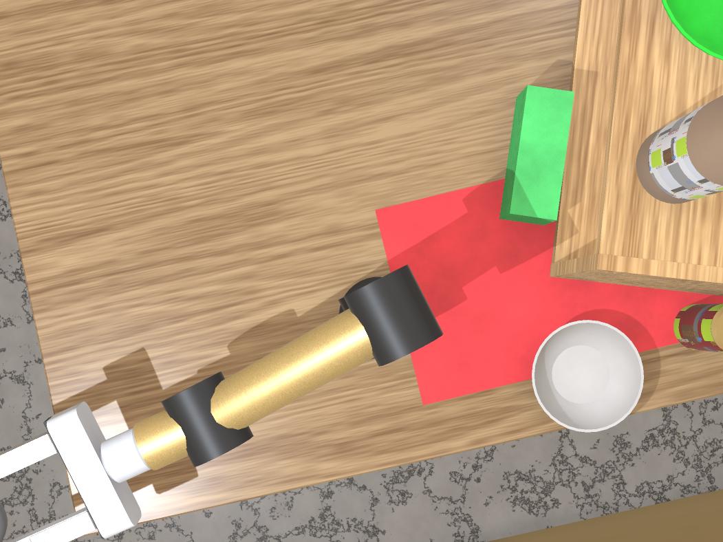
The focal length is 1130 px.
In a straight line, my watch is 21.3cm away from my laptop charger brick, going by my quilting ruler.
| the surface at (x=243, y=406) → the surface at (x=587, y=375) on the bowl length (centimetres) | 44.4 |
